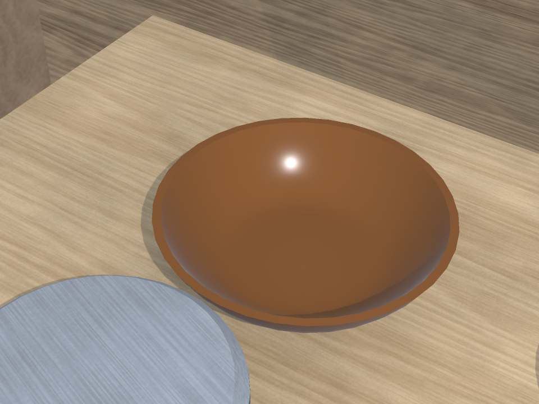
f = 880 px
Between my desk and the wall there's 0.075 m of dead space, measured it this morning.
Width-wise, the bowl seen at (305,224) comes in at 0.102 m.
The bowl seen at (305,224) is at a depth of 0.328 m.
